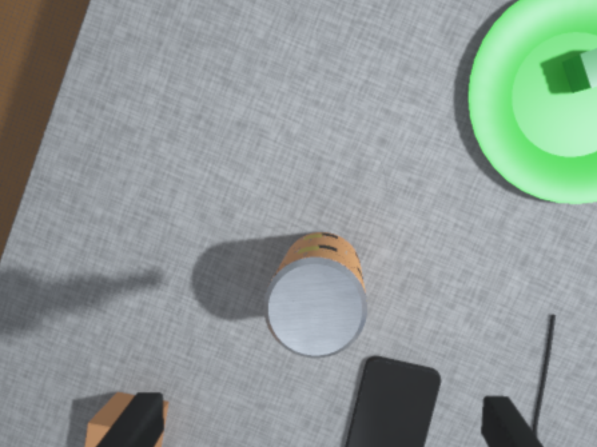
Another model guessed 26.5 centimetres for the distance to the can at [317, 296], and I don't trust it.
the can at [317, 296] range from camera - 30.1 centimetres
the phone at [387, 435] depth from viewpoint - 42.2 centimetres
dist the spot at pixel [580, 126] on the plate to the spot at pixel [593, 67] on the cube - 5.6 centimetres
